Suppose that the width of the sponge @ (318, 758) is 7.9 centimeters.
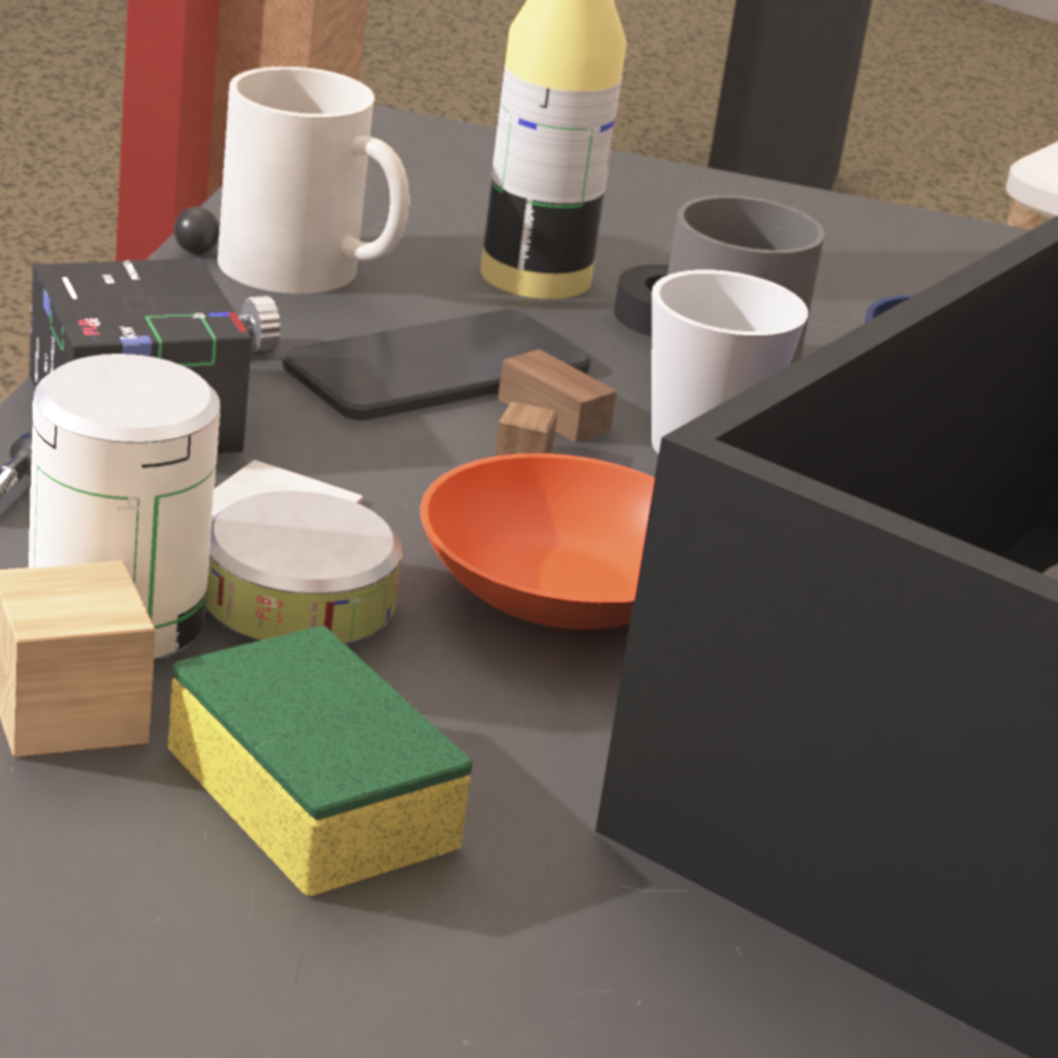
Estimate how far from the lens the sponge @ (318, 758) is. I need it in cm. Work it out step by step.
Physical size = 7.9 cm, as given
Edges: (241, 826), (390, 686)
Size in pixels = sqrt((390 - 241)^2 + (826 - 686)^2) = 204 px
Focal length ≈ 2490 px
Distance from the camera = focal length * physical size / size in pixels = 2490 * 7.9 / 204 = 96.4 cm
